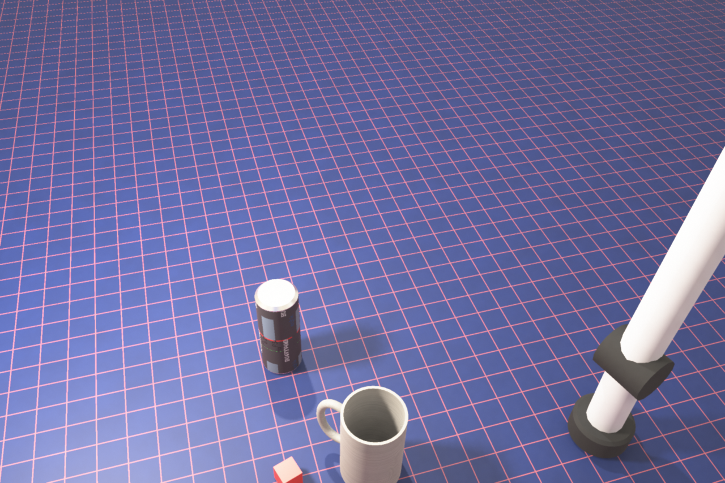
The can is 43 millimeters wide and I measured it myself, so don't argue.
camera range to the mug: 666 millimeters
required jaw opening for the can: 43 millimeters
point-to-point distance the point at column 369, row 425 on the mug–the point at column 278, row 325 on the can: 136 millimeters
